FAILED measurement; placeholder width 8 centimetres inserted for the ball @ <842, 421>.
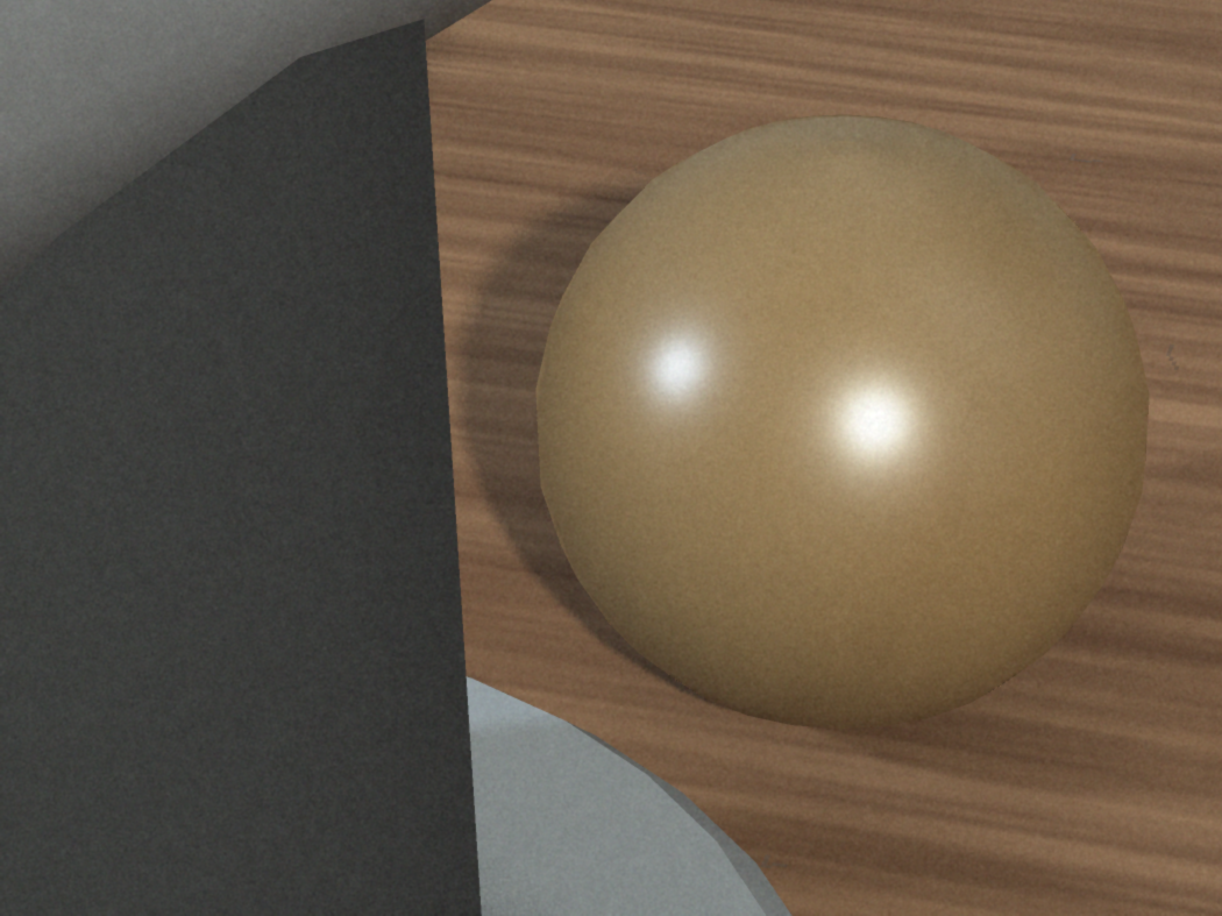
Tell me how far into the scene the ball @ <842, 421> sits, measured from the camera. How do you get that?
Physical span: about 6.5 cm
Endpoints: (538, 436), (1148, 406)
Apparent span = sqrt((1148 - 538)^2 + (436 - 406)^2) = 611 px
Focal length: about 3520 px
Distance from the camera = focal length * physical span / apparent span = 3520 * 6.5 / 611 = 37.4 cm
